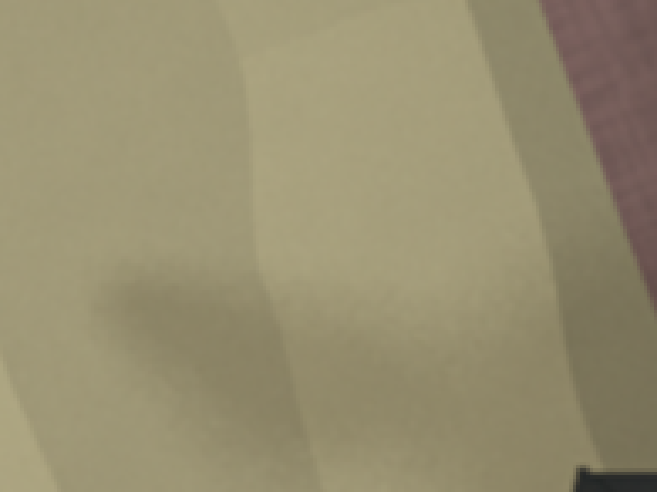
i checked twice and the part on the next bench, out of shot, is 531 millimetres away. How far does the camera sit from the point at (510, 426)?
181 millimetres
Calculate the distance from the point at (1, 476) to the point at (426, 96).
96 millimetres
